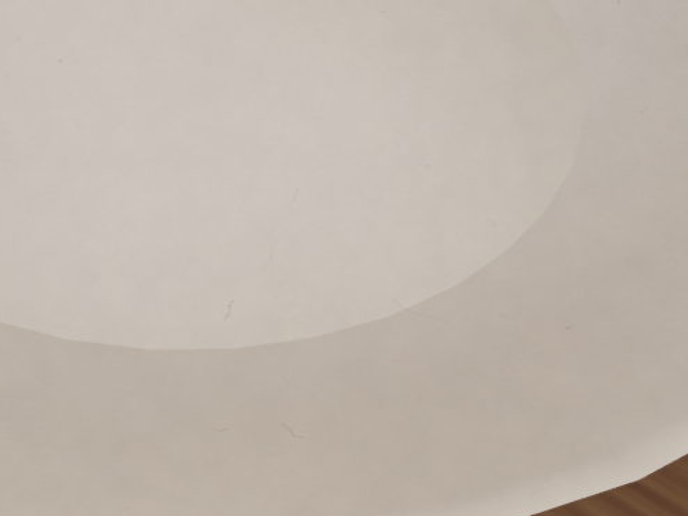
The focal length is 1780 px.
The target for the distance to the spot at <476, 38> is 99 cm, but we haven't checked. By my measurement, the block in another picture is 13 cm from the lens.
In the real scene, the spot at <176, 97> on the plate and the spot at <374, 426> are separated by 7 cm, point to point.
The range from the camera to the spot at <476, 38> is 24 cm.
